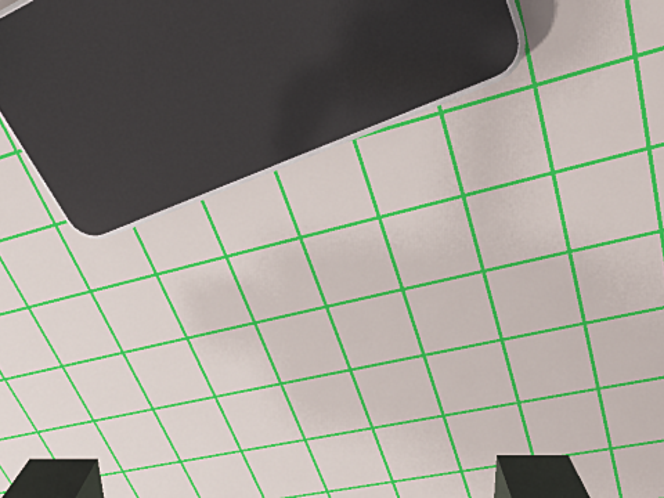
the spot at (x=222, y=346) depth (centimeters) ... 24.2
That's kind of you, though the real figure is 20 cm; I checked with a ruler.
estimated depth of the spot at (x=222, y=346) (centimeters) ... 20
